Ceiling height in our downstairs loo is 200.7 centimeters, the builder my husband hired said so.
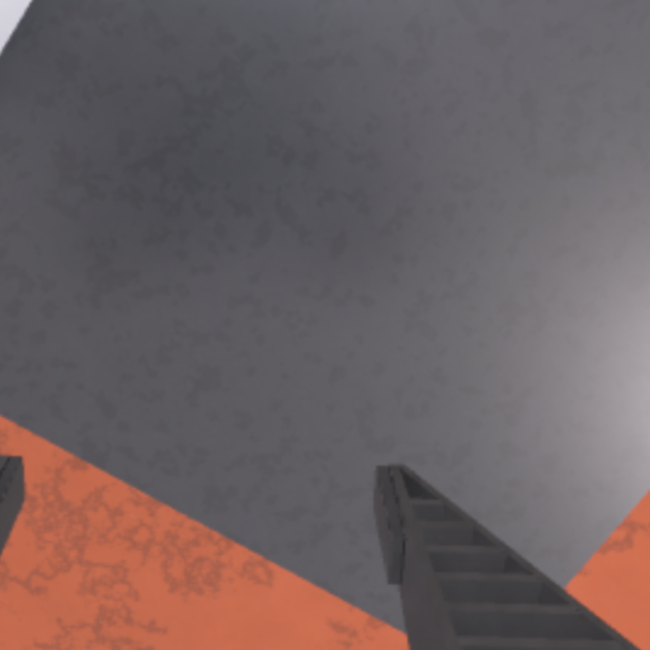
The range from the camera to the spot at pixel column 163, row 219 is 21.9 centimeters.
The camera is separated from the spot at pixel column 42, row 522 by 111 centimeters.
